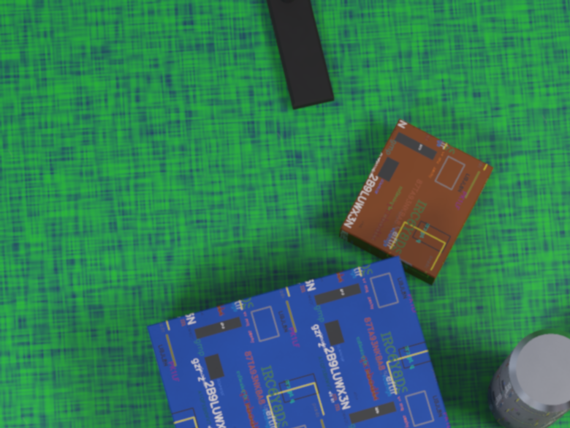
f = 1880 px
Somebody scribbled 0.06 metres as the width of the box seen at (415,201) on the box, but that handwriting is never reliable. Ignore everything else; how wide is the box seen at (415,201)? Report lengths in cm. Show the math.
Distance from the camera ≈ 129.6 cm
Opposite edges: (368, 177), (463, 227)
Apparent span = sqrt((463 - 368)^2 + (227 - 177)^2) = 107 px
True span = distance from the camera * apparent span / focal length = 129.6 * 107 / 1880 = 7.4 cm
